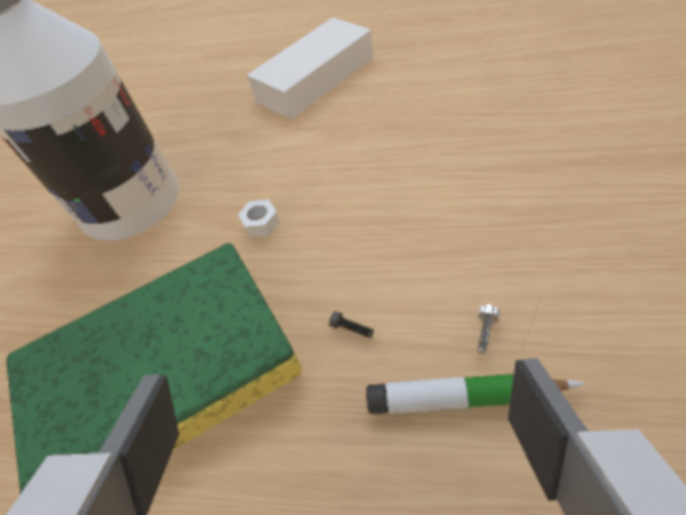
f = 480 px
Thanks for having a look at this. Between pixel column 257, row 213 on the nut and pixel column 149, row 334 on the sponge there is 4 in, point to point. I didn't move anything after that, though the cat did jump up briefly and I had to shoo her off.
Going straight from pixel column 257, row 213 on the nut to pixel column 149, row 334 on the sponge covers 4 in.
